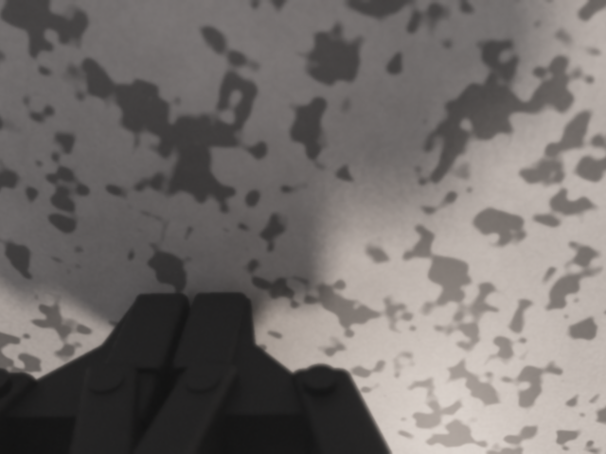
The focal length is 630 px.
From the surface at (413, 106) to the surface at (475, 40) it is 12 mm.
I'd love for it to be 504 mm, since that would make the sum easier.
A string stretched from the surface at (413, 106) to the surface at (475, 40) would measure 12 mm.
